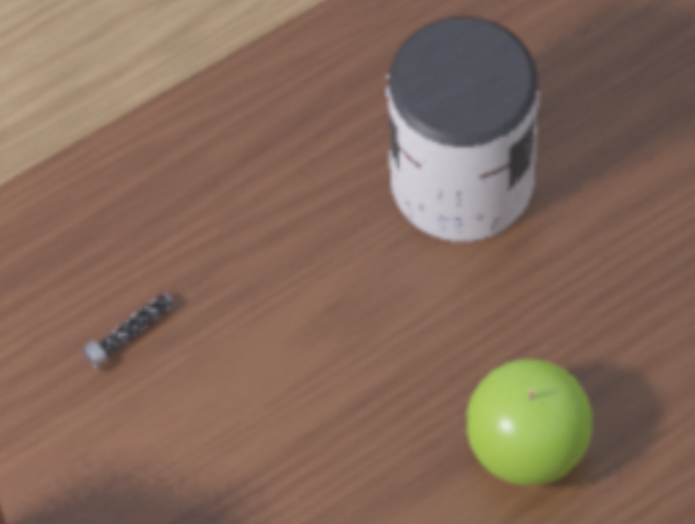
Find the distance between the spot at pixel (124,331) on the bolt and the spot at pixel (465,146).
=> 0.2 m
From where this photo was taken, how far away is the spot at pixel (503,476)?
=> 1.55 m
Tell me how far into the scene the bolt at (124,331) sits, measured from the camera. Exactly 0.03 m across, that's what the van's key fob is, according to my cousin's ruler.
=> 1.6 m
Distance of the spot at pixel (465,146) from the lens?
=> 1.54 m
